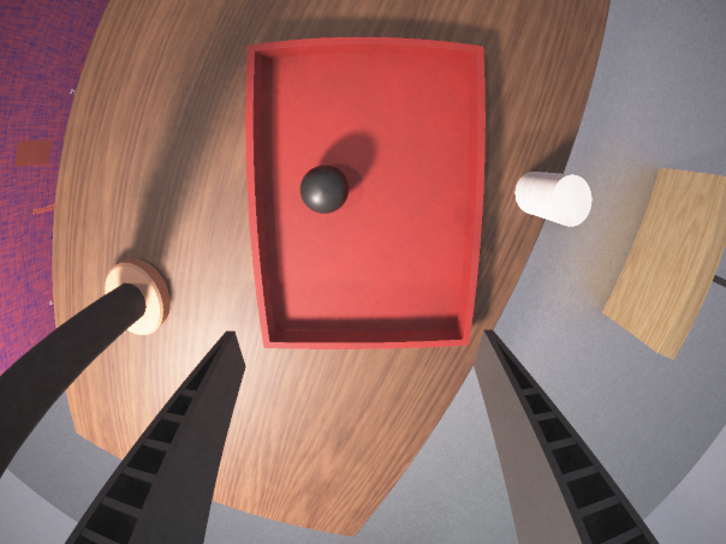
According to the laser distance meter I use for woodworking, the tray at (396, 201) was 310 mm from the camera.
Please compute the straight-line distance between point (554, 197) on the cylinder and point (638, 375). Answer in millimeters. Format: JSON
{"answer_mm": 2009}
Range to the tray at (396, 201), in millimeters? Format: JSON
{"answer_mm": 310}
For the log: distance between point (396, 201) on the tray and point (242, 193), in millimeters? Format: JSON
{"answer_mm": 151}
